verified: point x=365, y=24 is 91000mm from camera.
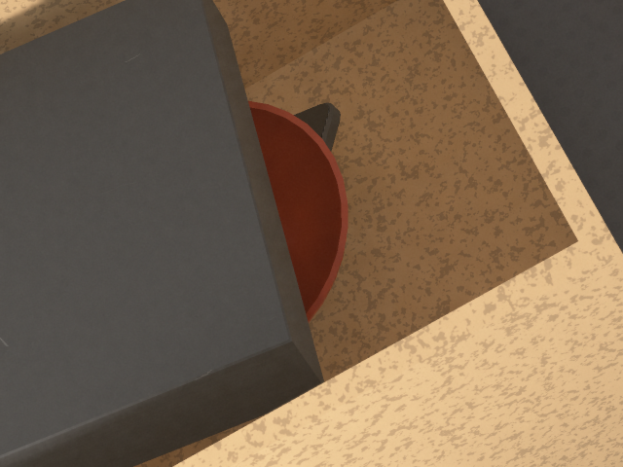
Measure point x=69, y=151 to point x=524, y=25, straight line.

Approximately 270mm

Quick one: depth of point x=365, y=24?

About 1020mm, going by the photo. Is 91000mm a typo?

